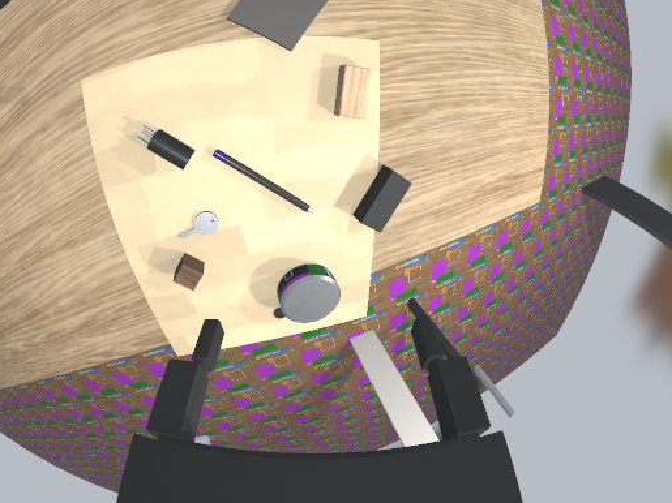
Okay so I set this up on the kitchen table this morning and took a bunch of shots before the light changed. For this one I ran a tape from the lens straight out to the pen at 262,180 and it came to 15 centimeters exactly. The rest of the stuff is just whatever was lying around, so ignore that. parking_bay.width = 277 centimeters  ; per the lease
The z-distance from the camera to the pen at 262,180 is 15 centimeters.
